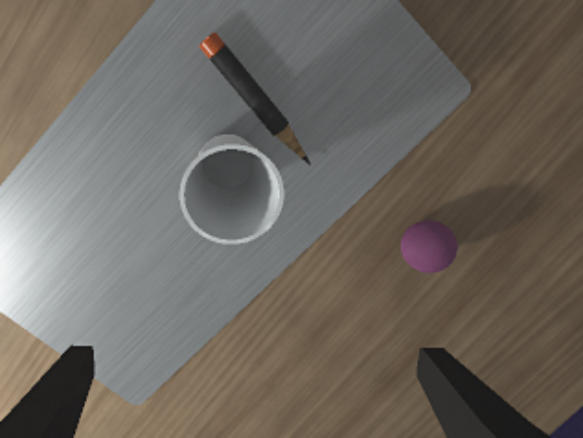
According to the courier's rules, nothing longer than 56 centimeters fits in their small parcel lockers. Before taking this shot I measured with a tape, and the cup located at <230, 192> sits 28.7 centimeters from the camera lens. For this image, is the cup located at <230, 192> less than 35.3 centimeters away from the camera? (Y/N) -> Y
